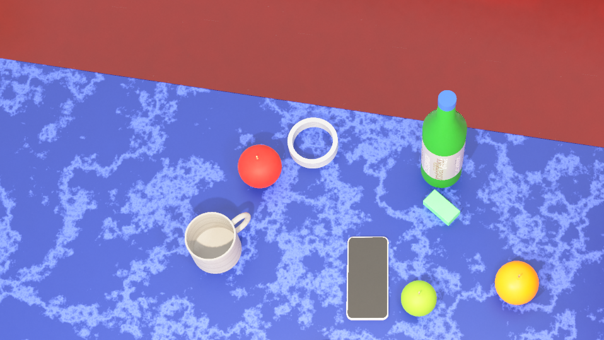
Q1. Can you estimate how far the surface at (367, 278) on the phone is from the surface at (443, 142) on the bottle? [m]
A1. 0.29

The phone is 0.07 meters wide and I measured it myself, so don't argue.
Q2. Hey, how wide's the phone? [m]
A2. 0.07

